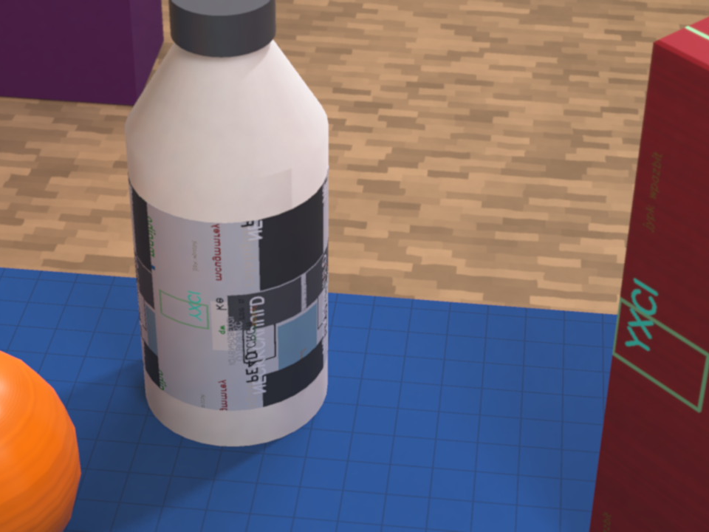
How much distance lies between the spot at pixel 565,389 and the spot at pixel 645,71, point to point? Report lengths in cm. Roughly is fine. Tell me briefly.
~153 centimetres
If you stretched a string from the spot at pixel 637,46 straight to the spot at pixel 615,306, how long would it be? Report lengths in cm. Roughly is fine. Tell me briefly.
roughly 53 centimetres
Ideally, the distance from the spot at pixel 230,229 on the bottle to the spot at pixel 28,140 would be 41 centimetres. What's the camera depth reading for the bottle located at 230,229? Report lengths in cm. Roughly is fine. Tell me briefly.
Roughly 49 centimetres from the viewpoint.
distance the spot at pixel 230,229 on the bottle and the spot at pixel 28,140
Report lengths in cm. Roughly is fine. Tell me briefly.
Just about 146 centimetres.
